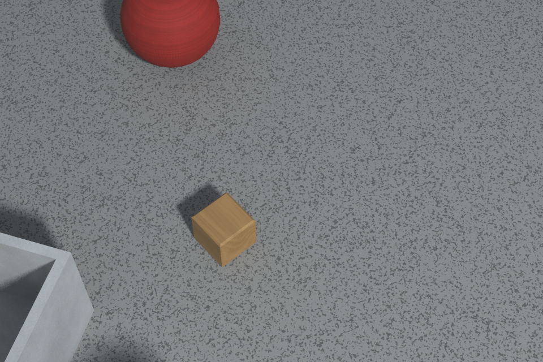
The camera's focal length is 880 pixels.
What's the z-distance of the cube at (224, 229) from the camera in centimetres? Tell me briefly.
54.8 centimeters.
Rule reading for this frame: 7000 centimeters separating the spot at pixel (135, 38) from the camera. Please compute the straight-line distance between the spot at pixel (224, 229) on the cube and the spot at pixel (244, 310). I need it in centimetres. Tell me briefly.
Around 5.2 centimeters, point to point.
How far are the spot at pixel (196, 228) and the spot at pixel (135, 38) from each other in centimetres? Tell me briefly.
It comes to 15.2 centimeters.
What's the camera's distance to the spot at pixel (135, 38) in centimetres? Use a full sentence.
I think there's been a mix-up: it looks like 61.9 centimeters, not 7000 centimeters.
